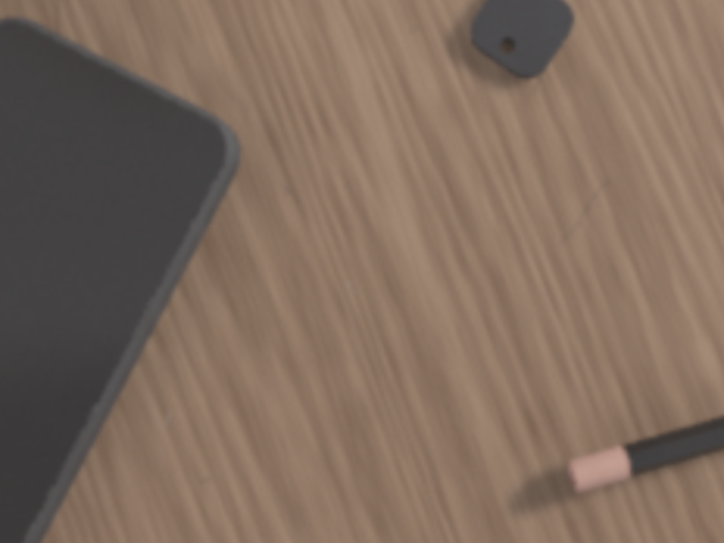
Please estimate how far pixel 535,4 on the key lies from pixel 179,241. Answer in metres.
Measured point to point, pixel 535,4 on the key and pixel 179,241 are 0.104 m apart.

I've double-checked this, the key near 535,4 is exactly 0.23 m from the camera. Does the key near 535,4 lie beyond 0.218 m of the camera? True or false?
True

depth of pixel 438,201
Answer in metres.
Pixel 438,201 has a depth from the camera of 0.233 m.

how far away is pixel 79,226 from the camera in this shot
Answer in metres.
Pixel 79,226 is at a depth of 0.237 m.

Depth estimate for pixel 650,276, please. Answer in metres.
The range from the camera to pixel 650,276 is 0.224 m.

